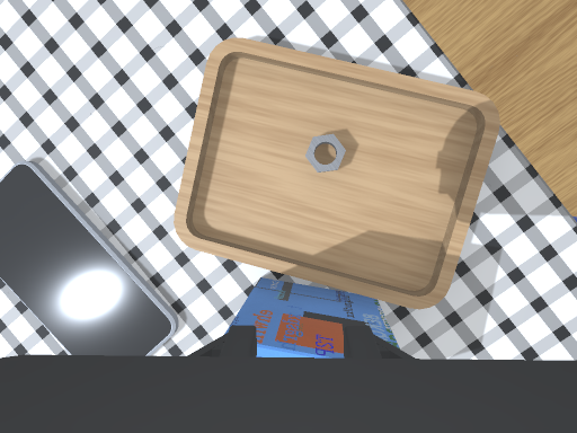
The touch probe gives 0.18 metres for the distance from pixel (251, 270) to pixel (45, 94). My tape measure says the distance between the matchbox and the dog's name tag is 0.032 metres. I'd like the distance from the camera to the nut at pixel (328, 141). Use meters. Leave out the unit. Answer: 0.214
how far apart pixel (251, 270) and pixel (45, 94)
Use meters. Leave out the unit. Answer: 0.18
